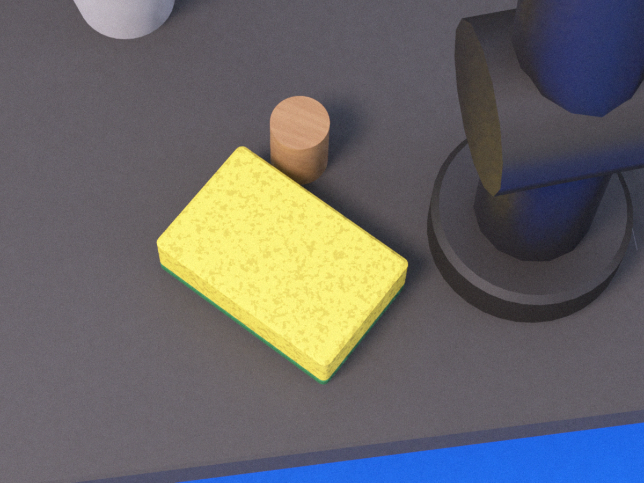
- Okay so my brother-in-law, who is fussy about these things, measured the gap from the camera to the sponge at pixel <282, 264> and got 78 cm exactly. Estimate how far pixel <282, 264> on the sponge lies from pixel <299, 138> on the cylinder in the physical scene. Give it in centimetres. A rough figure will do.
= 6
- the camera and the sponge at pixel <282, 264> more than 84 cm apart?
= no
